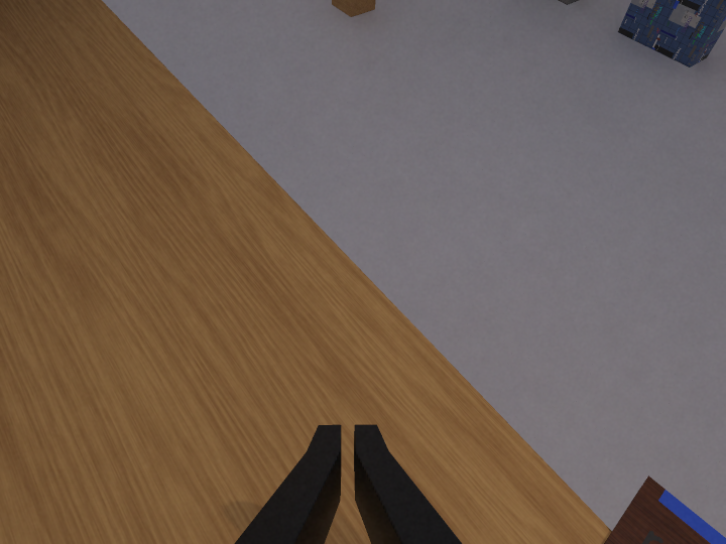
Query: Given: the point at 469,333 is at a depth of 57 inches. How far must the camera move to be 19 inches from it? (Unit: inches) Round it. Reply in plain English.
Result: It works out to 38 inches.
